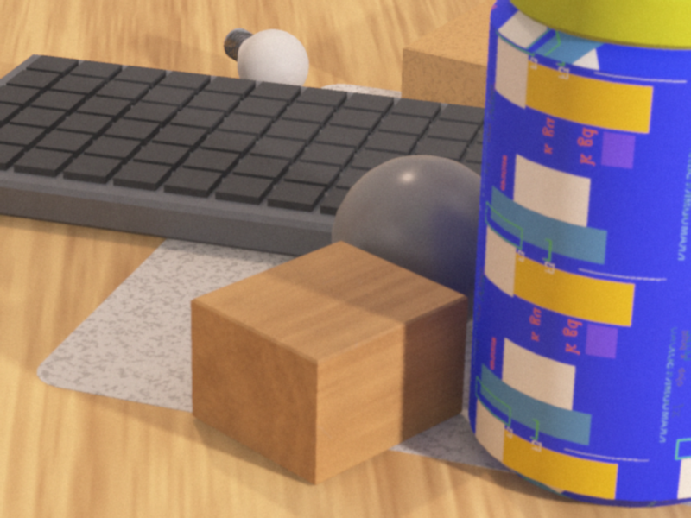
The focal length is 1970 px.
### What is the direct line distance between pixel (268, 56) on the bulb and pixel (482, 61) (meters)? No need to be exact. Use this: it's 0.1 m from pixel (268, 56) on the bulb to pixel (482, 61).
0.1 m.

